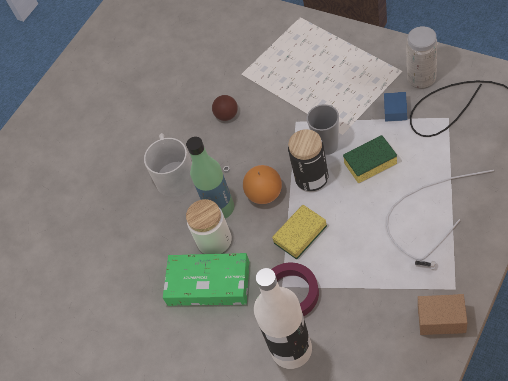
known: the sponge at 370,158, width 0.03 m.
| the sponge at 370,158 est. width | 0.03 m |
